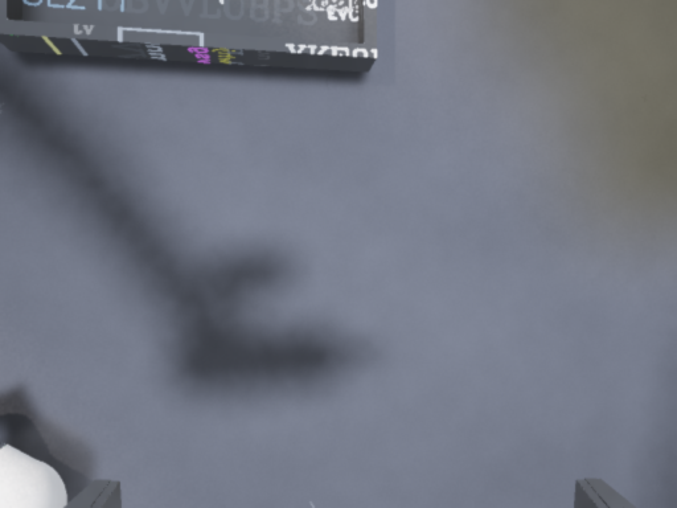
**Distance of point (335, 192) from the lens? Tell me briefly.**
The distance between the lens and point (335, 192) is 8.3 in.

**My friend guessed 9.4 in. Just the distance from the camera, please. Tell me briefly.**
The camera is separated from point (335, 192) by 8.3 in.

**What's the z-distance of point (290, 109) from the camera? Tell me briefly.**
Point (290, 109) has a depth from the camera of 8.3 in.

